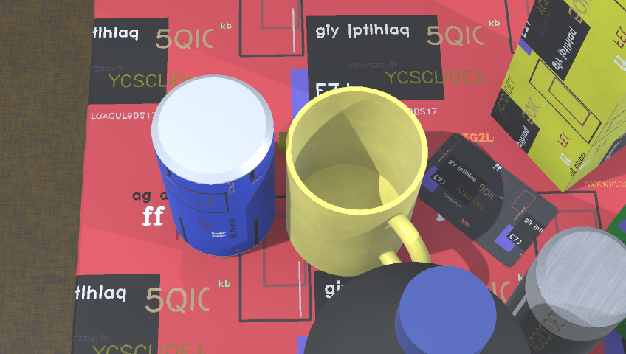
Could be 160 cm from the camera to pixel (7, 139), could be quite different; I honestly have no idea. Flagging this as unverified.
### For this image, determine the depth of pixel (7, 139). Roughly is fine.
Depth: 166 cm.

